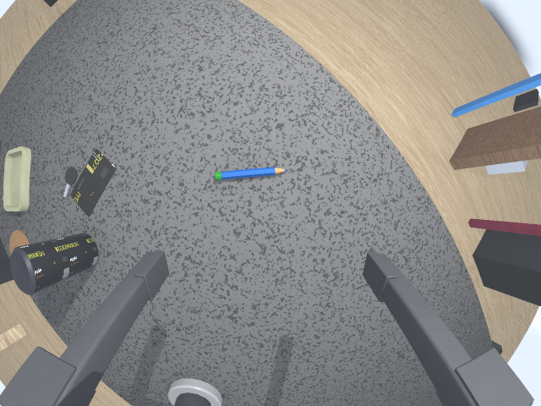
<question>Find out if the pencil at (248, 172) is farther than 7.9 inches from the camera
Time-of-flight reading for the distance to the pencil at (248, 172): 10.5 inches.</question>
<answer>yes</answer>
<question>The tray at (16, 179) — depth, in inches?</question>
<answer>9.2 inches</answer>
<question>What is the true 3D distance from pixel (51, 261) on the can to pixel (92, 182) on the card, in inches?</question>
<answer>5.3 inches</answer>
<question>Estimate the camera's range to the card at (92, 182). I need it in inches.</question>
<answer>10 inches</answer>
